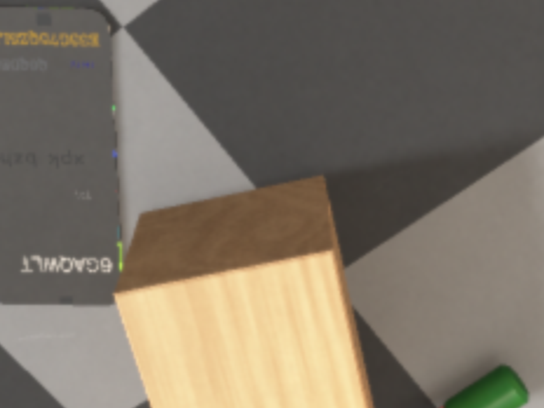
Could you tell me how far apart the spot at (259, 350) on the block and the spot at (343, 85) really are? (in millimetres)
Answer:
46 mm.
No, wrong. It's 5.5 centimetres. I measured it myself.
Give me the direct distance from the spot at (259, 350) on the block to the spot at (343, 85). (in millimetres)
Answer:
55 mm.
